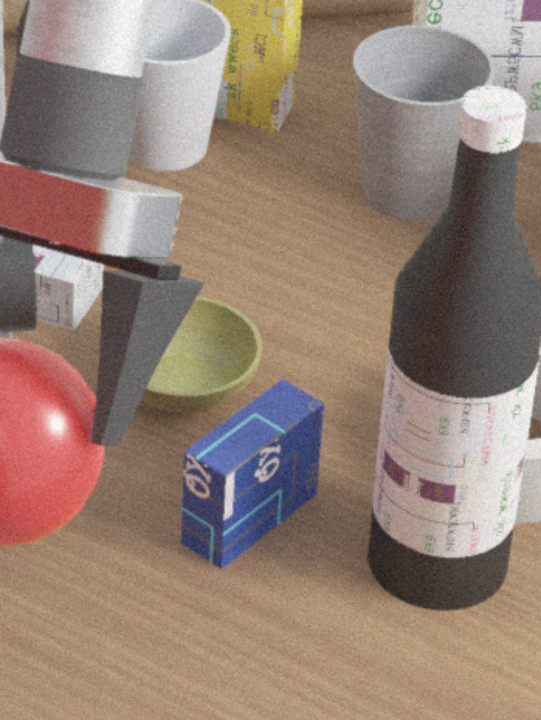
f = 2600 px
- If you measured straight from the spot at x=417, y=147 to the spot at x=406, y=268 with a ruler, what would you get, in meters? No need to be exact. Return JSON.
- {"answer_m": 0.32}
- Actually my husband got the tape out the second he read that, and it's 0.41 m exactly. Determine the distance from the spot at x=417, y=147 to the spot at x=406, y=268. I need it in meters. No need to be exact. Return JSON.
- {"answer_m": 0.41}
